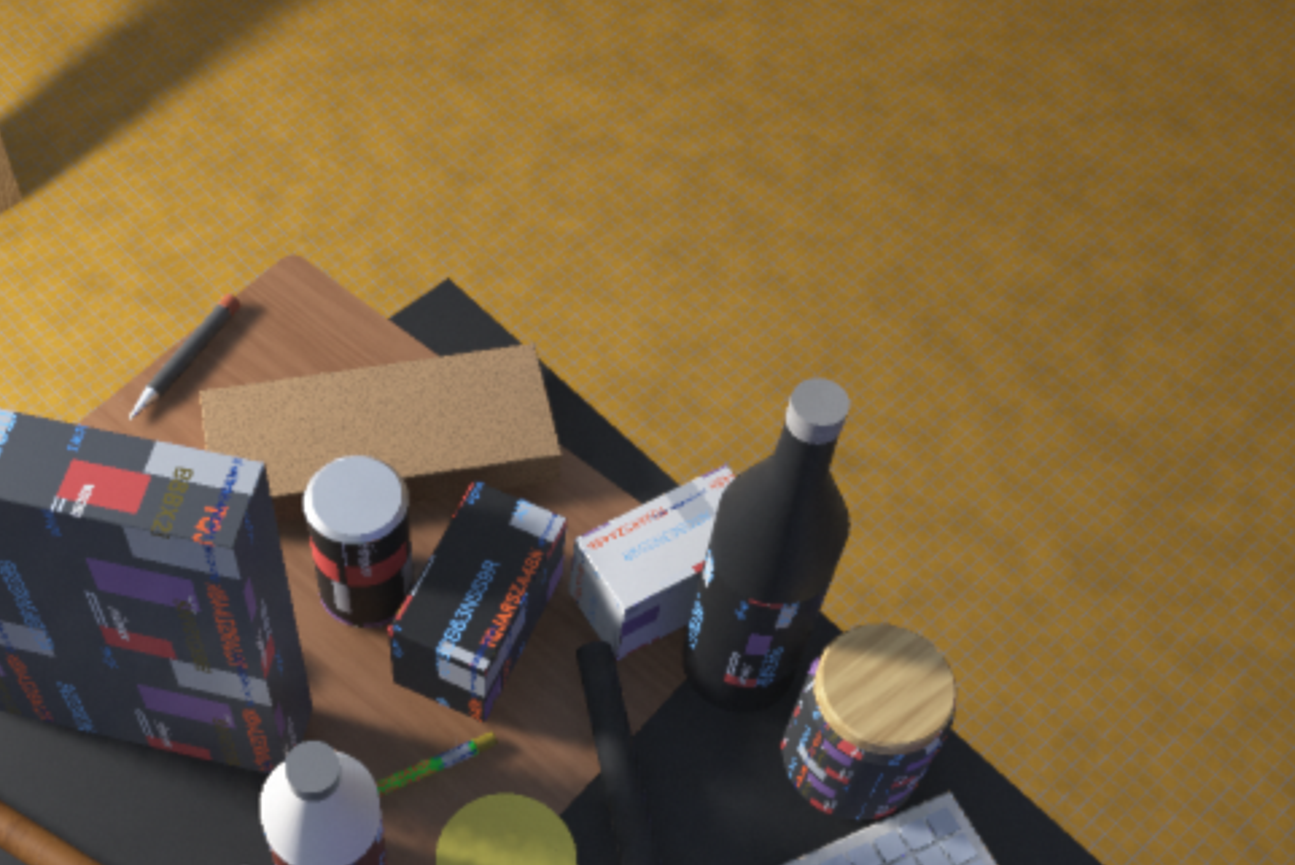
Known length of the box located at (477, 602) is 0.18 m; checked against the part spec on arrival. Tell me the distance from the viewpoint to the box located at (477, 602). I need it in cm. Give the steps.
True size ≈ 18.0 cm (your figure)
Edges: (425, 696), (527, 503)
Size in the image = √((527 − 425)² + (696 − 503)²) = 218 px
Focal length ≈ 1620 px
Depth = focal length × true size ÷ size in the image = 1620 × 18.0 ÷ 218 = 133.8 cm
